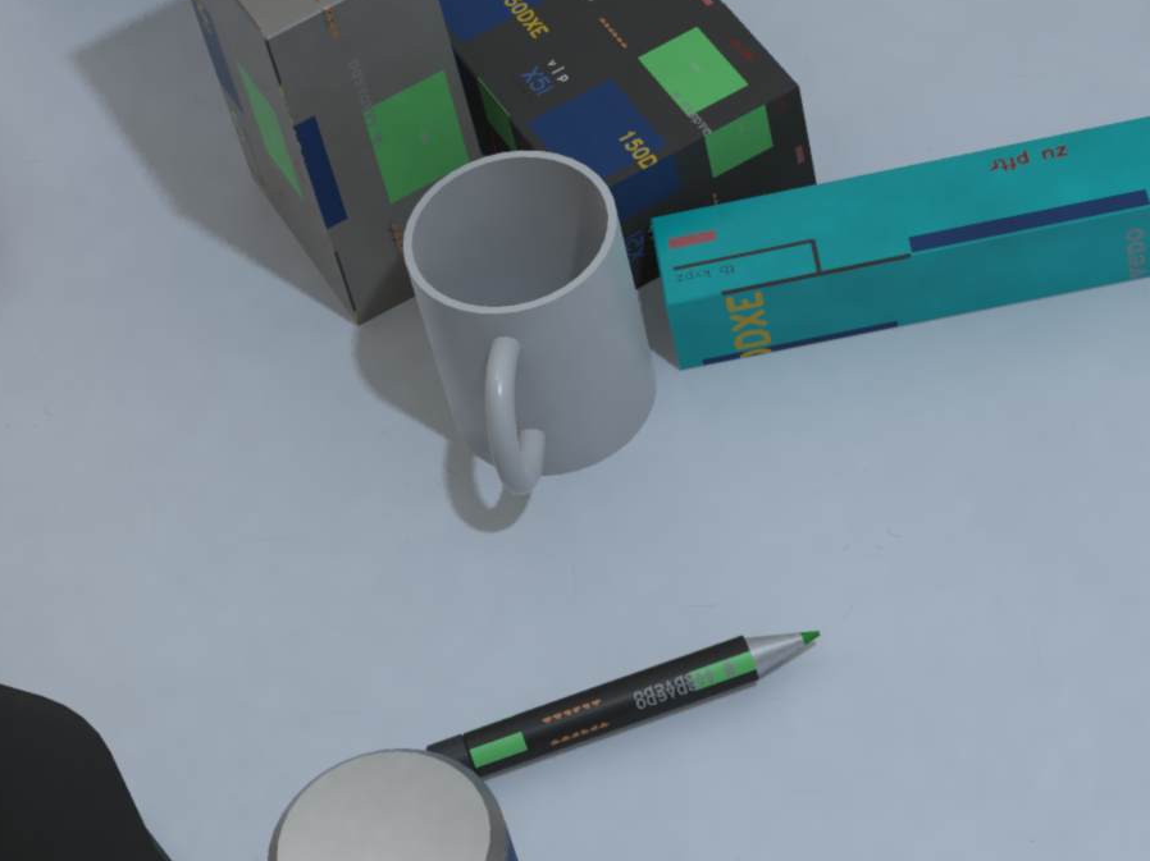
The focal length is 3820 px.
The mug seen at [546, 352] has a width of 0.07 m.
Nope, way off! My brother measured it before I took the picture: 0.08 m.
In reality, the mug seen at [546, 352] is 0.08 m wide.
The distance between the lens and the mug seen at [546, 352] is 1.42 m.
